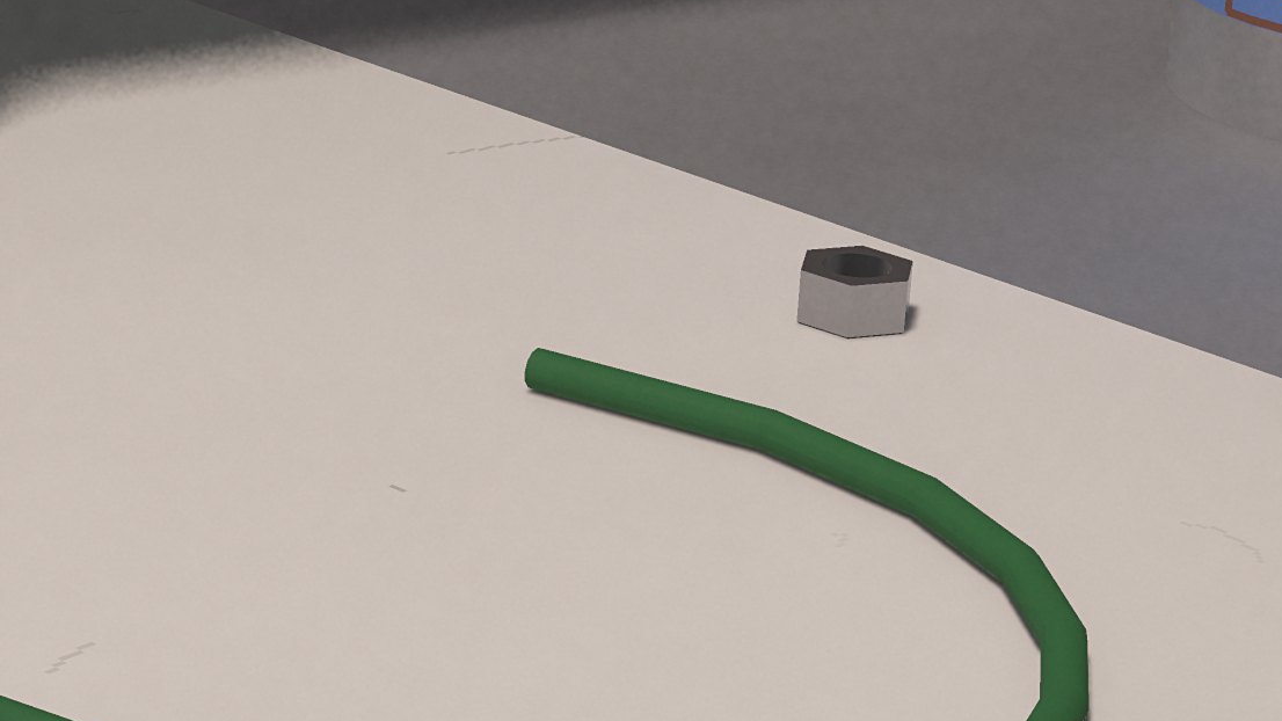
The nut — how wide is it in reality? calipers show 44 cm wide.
I think there's been a mix-up: it looks like 1.3 cm, not 44 cm.
